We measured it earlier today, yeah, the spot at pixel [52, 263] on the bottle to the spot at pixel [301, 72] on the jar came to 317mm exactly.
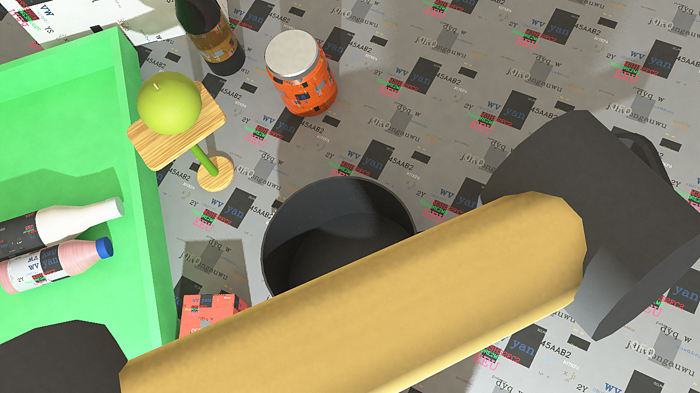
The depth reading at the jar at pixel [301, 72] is 849mm.
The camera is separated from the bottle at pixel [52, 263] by 876mm.
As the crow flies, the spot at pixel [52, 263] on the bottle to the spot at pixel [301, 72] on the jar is 317mm.
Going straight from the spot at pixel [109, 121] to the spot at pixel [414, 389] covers 459mm.
